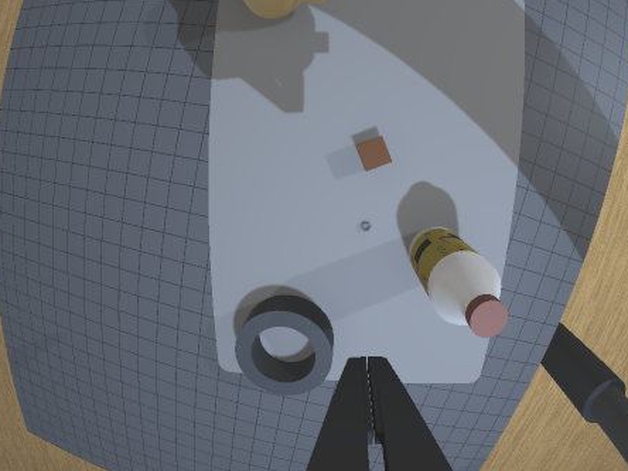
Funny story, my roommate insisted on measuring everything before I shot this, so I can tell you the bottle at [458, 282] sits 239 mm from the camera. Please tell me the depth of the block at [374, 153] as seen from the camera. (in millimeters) 324 mm
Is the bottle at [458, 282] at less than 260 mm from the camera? yes
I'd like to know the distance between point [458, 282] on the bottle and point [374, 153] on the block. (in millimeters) 141 mm
